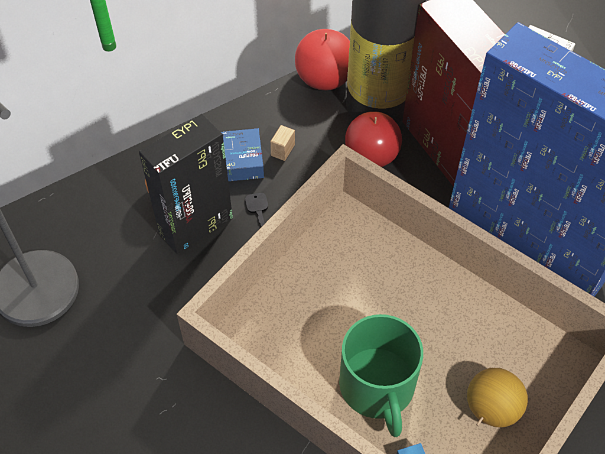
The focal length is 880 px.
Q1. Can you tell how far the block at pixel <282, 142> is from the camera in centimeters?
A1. 114.2 centimeters

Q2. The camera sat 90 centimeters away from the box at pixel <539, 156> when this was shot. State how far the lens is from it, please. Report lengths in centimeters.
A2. 90 centimeters

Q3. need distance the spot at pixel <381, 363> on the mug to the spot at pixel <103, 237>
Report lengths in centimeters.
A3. 38.2 centimeters

